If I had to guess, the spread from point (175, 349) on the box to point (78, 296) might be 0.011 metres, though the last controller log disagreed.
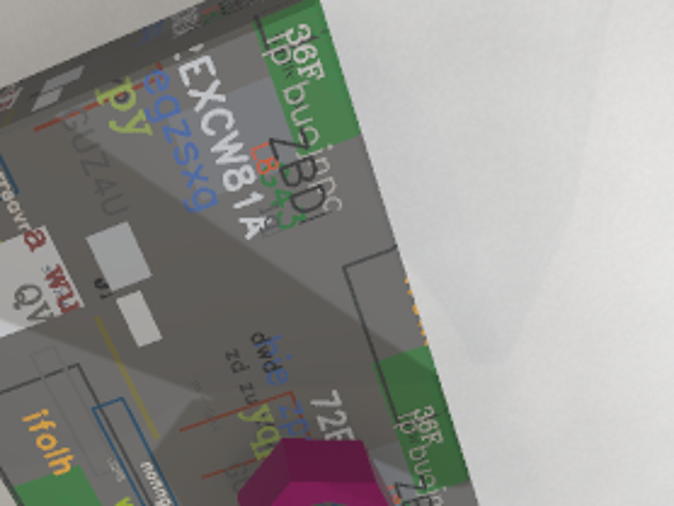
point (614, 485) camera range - 0.179 metres.
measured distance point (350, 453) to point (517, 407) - 0.052 metres.
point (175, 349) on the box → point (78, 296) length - 0.015 metres.
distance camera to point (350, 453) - 0.125 metres.
